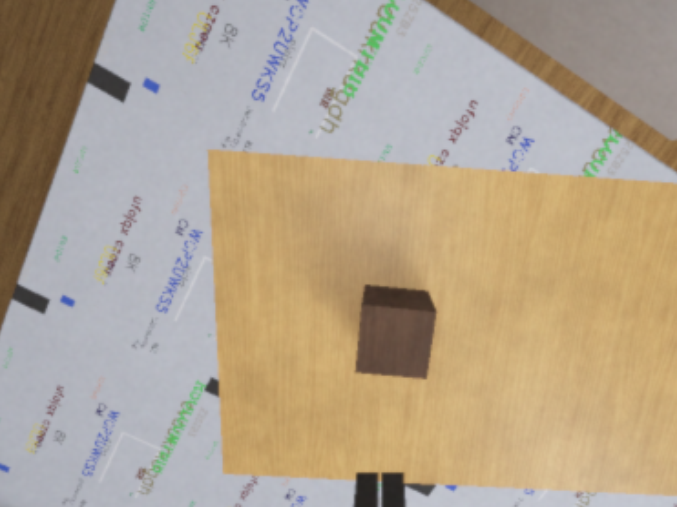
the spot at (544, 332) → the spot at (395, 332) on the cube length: 0.126 metres
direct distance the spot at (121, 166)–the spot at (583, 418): 0.391 metres
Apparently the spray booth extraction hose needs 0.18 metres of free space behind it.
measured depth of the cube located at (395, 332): 0.239 metres
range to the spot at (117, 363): 0.318 metres
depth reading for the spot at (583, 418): 0.283 metres
